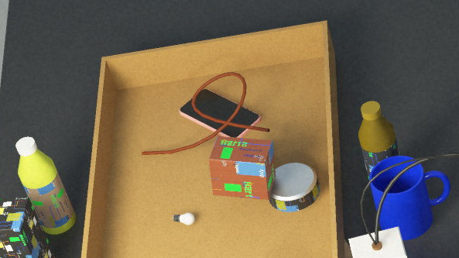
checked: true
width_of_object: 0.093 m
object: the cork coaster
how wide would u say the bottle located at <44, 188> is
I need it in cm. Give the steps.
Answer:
Depth ≈ 272.0 cm
Opposite edges: (26, 192), (60, 177)
Size in the image = sqrt((60 - 26)^2 + (192 - 177)^2) = 37 px
Focal length ≈ 1700 px
Physical size = depth * size in the image / focal length = 272.0 * 37 / 1700 = 5.9 cm
